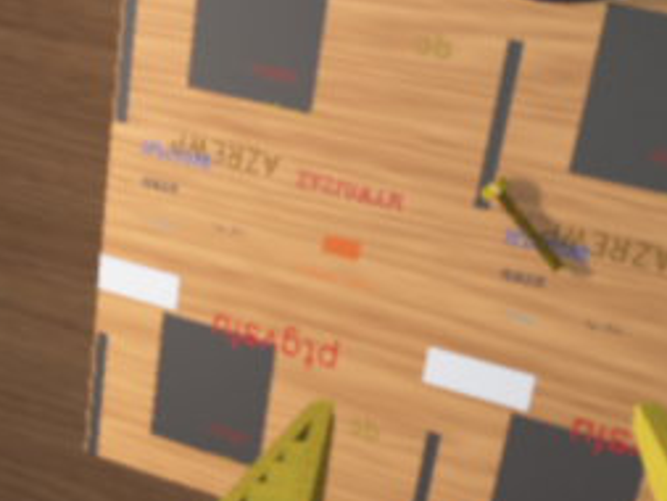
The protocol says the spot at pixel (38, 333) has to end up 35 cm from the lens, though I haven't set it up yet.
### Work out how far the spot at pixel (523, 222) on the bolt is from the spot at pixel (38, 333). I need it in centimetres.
110.2cm.

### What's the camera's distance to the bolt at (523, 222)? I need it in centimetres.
33.5cm.

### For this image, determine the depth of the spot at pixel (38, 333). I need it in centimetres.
131.1cm.

